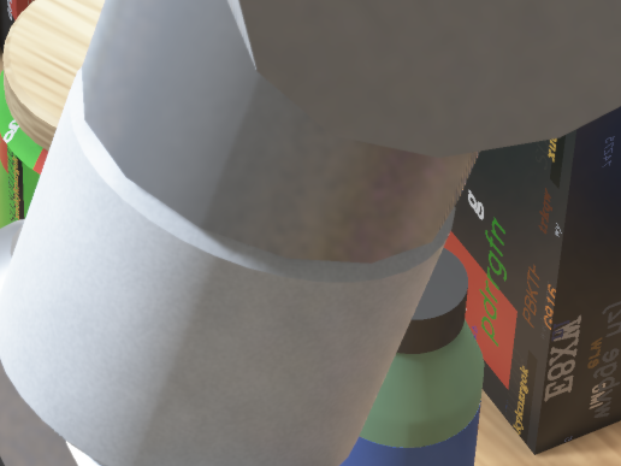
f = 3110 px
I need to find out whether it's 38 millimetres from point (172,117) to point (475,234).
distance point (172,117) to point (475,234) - 466 millimetres
